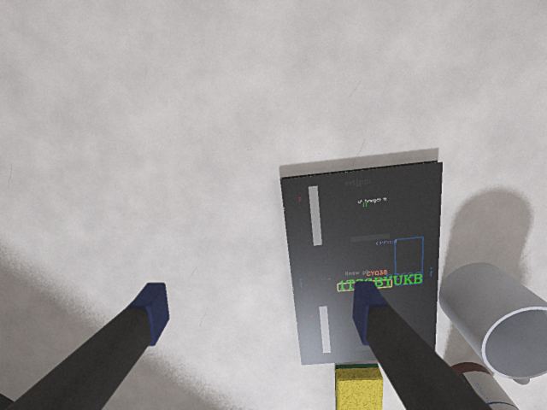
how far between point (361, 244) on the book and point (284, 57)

About 21.5 cm.

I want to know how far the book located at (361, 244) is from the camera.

About 34.2 cm.

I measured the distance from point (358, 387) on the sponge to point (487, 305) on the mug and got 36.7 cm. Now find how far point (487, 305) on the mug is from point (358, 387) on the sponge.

36.7 cm.

